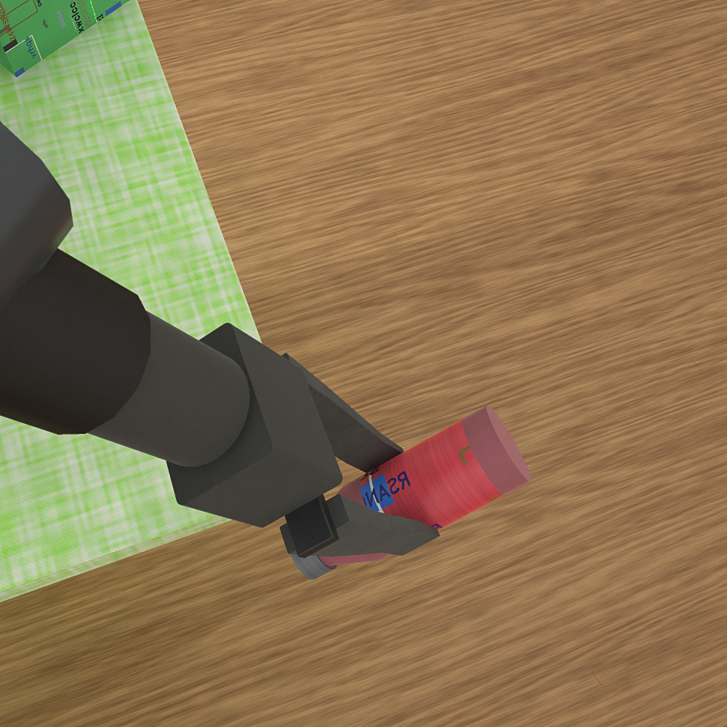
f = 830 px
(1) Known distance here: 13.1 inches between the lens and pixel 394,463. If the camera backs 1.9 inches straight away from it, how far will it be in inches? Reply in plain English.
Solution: It works out to 15 inches.
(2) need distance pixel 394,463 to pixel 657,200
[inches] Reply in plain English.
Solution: Straight line: 37.4 inches.
